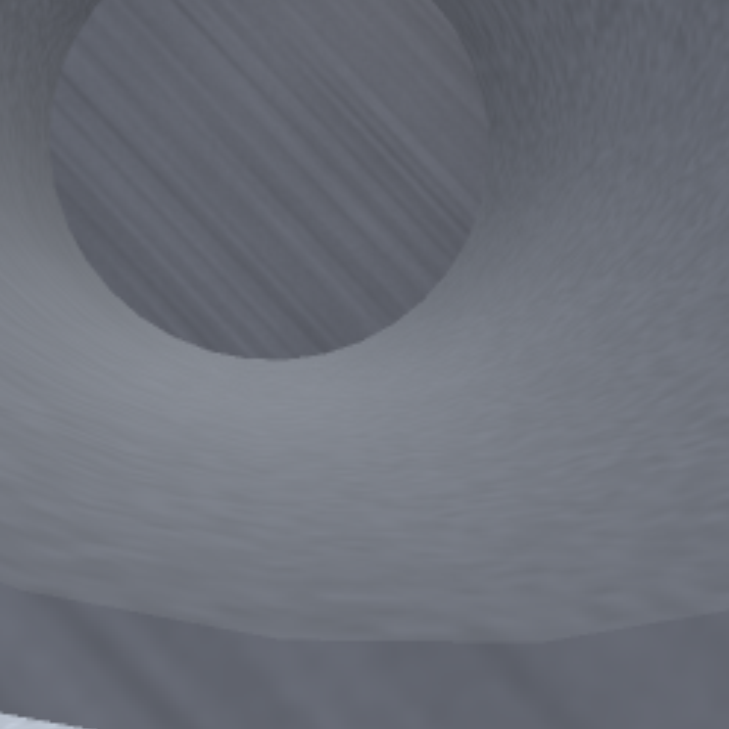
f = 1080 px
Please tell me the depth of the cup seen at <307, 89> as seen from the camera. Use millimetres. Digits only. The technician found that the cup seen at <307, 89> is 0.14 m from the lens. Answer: 140
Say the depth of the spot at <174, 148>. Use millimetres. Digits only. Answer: 137
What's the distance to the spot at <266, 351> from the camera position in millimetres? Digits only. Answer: 138
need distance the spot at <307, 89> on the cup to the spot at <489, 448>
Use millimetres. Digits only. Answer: 90
